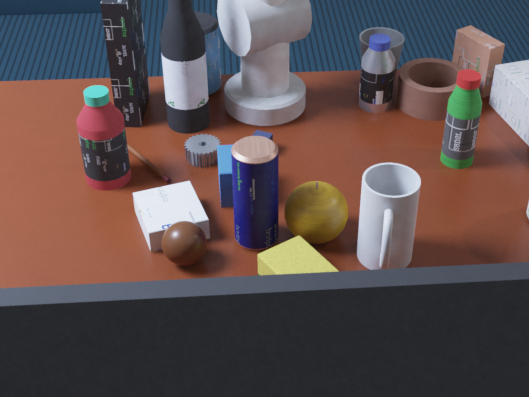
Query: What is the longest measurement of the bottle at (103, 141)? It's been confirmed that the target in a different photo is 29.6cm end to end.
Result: 13.8cm
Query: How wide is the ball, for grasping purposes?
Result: 5.1cm
